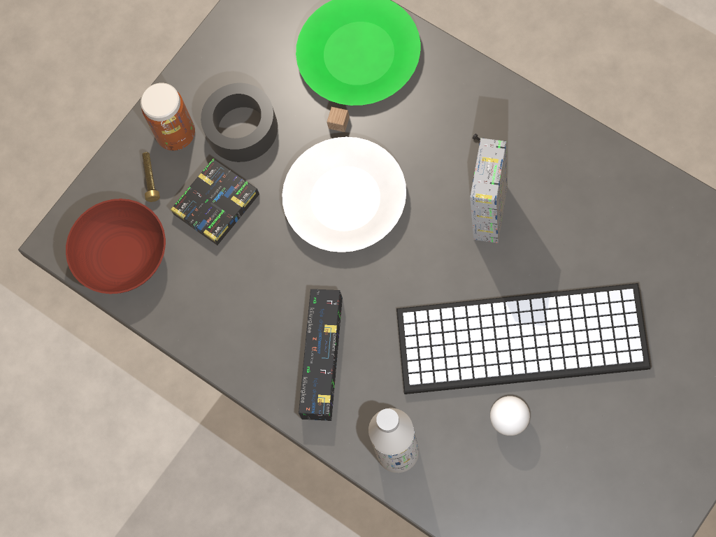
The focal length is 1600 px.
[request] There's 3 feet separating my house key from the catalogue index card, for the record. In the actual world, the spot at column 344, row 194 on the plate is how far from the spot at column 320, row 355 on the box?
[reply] roughly 0.9 feet
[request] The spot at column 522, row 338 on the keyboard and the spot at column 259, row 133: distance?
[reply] roughly 1.7 feet
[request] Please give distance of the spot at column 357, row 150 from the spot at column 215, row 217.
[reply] roughly 0.8 feet
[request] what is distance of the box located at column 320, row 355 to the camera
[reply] roughly 7.7 feet
